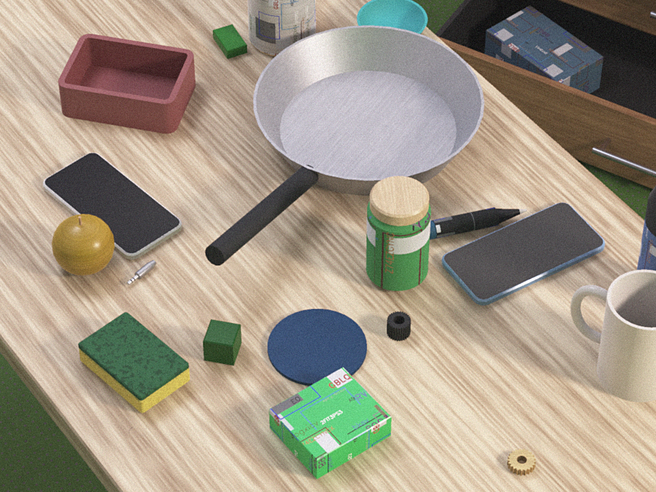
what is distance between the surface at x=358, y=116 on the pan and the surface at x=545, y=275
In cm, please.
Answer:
The direct distance between the surface at x=358, y=116 on the pan and the surface at x=545, y=275 works out to 29 cm.
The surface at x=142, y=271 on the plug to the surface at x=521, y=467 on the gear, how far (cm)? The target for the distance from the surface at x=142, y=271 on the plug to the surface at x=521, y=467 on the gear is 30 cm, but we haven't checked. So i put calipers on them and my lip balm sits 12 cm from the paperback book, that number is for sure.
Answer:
The Euclidean distance from the surface at x=142, y=271 on the plug to the surface at x=521, y=467 on the gear measures 43 cm.
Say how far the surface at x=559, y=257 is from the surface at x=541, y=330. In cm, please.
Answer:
A string stretched from the surface at x=559, y=257 to the surface at x=541, y=330 would measure 9 cm.
